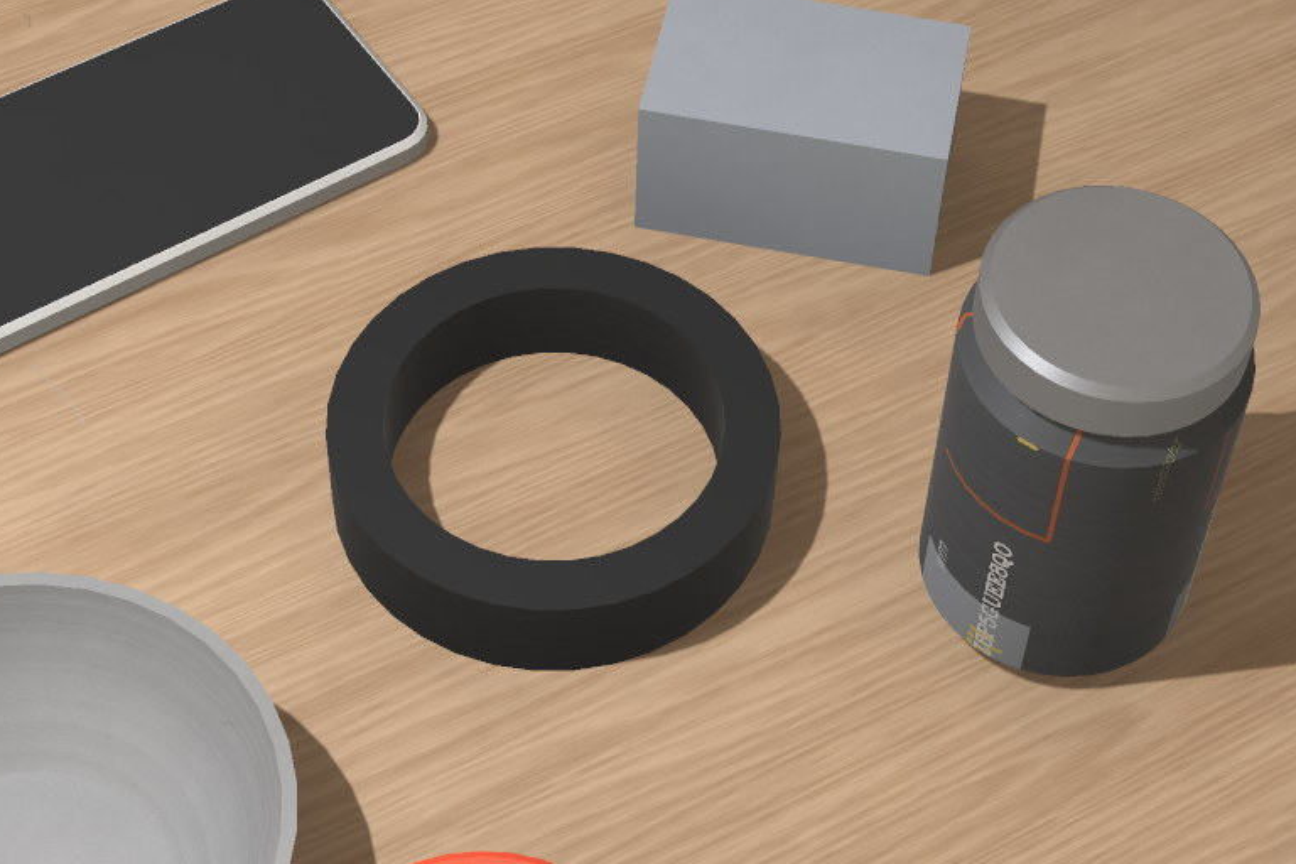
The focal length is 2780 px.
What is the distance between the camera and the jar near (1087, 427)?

About 21 in

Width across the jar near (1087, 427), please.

About 2 in

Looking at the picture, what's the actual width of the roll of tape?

About 4 in

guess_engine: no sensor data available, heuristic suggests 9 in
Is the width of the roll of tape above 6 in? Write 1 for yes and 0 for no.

0

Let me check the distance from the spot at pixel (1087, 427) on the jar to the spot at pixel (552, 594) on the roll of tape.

About 5 in

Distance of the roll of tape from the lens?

About 23 in

